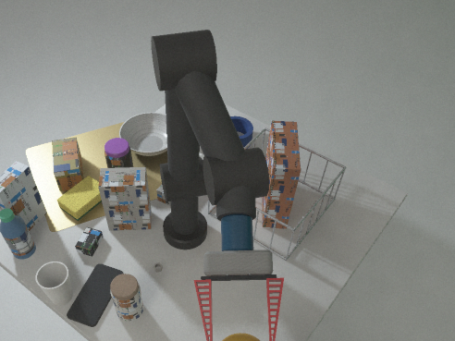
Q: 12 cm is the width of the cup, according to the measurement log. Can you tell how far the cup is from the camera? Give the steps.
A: Actual size ~ 12.0 cm (from the question)
Opposite edges: (43, 265), (71, 298)
Size in the image = sqrt((71 - 43)**2 + (298 - 265)**2) = 43 px
Focal length ~ 470 px
Distance = focal length * actual size / size in the image = 470 * 12.0 / 43 = 131.2 cm
